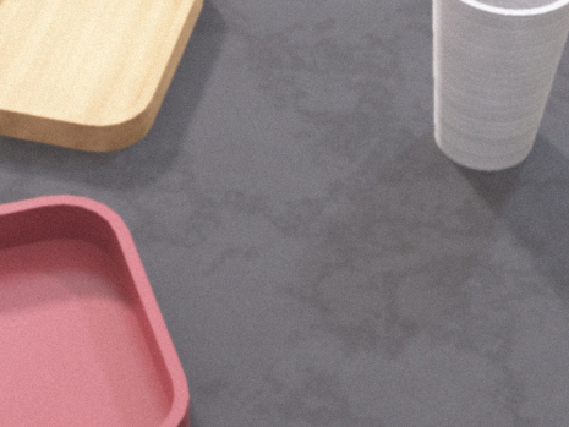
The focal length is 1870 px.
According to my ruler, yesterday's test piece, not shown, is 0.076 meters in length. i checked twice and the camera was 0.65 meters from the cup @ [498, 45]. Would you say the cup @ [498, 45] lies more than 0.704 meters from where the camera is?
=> Nope.
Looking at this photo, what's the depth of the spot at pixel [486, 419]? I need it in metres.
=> 0.616 meters.
